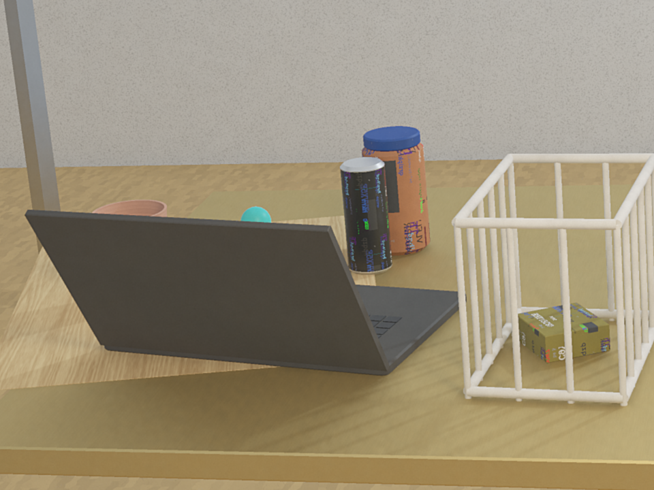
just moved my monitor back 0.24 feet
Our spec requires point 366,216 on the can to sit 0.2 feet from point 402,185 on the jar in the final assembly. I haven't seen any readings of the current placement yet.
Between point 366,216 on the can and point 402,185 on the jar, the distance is 0.3 feet.
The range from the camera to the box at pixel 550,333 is 6.2 feet.
